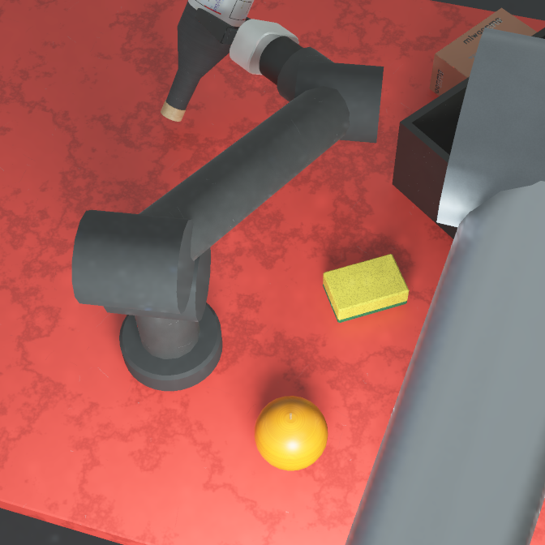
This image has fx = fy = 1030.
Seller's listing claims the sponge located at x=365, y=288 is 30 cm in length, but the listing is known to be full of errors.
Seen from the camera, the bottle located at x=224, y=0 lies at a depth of 126 cm.
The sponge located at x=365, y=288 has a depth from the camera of 120 cm.
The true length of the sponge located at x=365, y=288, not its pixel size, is 9 cm.
